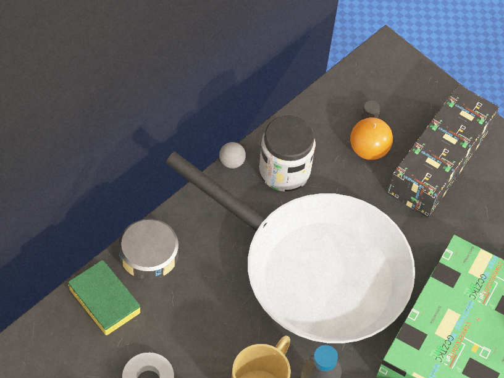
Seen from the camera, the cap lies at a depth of 6 feet.
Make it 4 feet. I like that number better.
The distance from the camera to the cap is 6 feet.
